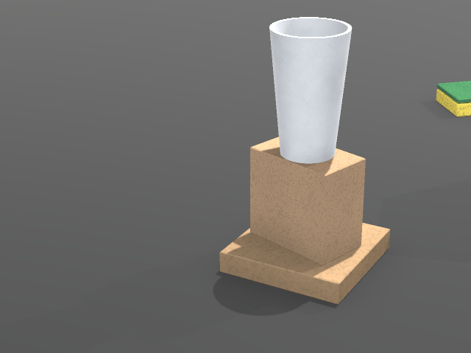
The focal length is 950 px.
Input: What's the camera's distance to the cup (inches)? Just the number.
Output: 29.6
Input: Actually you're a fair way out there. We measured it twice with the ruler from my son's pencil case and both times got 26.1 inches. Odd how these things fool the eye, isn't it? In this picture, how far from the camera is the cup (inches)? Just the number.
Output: 26.1
